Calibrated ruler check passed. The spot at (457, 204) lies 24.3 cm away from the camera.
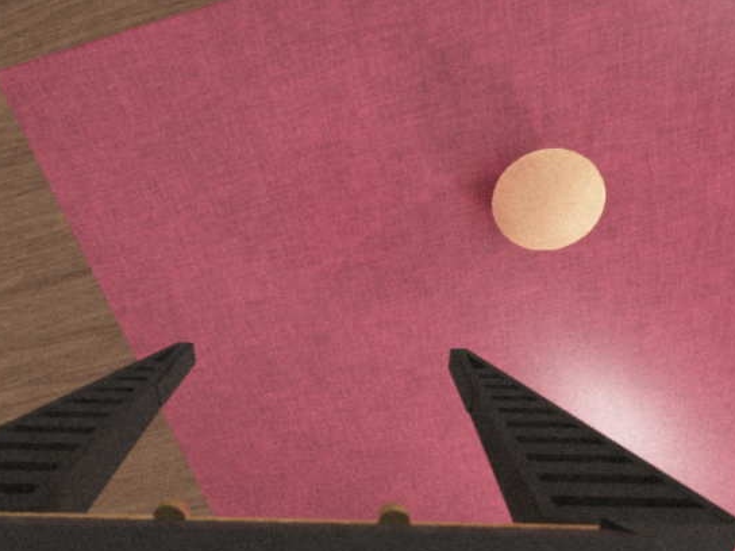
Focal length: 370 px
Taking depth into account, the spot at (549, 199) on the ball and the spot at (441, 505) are 27.3 cm apart.
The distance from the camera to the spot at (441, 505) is 32 cm.
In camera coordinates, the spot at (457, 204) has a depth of 24.3 cm.
